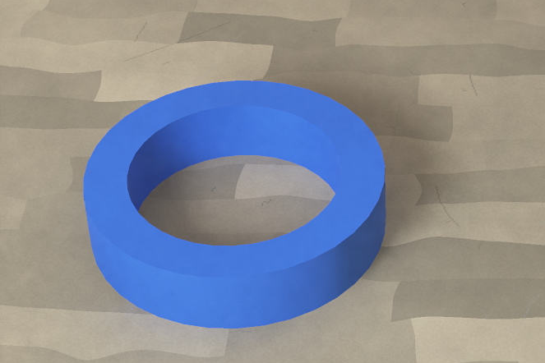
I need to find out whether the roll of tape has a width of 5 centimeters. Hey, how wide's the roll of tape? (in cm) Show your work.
Distance ≈ 61.5 cm
Edges: (85, 204), (385, 204)
Span in the image = 385 − 85 = 300 px
Focal length ≈ 1760 px
Physical span = distance × span in the image ÷ focal length = 61.5 × 300 ÷ 1760 = 10.5 cm
